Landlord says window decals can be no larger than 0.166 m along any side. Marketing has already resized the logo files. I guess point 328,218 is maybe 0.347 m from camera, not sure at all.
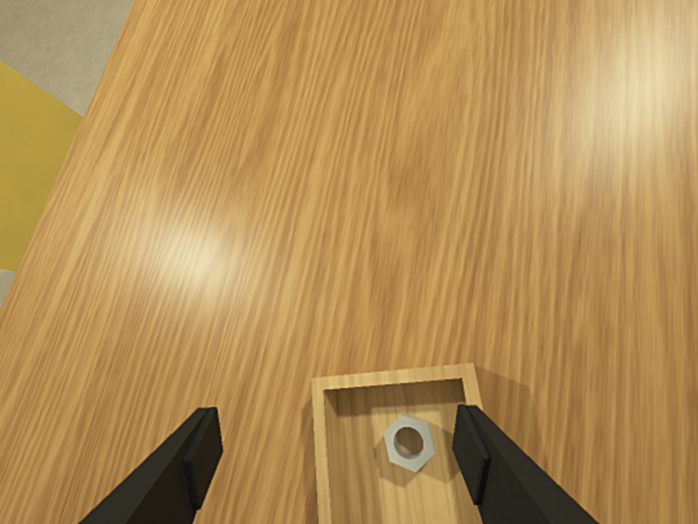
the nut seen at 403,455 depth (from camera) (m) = 0.189
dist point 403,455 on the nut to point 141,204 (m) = 0.322
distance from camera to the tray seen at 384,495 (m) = 0.193
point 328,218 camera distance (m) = 0.264
